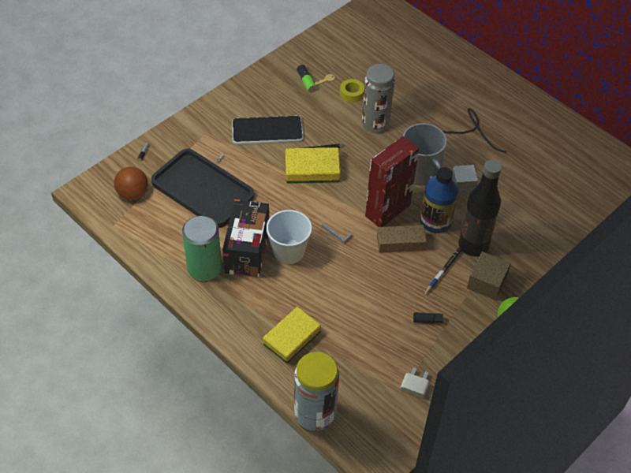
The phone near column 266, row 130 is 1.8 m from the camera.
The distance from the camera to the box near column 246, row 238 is 1.58 m.
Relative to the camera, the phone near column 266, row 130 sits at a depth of 1.8 m.
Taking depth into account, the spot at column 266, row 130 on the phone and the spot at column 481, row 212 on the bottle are 0.44 m apart.
